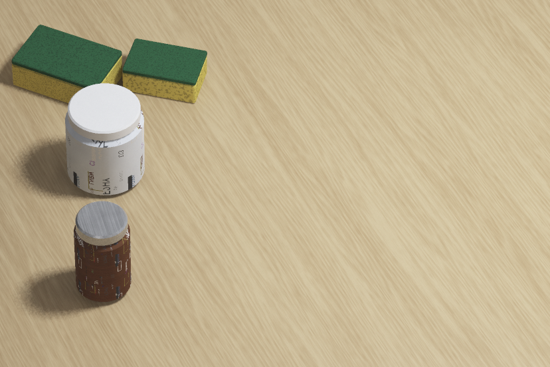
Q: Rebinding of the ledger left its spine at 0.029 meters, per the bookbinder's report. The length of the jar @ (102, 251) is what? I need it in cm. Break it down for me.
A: Distance ~ 266.4 cm
Endpoints: (100, 201), (104, 301)
Apparent size = sqrt((104 - 100)**2 + (301 - 201)**2) = 100 px
Focal length ~ 2450 px
Physical size = distance * apparent size / focal length = 266.4 * 100 / 2450 = 10.9 cm
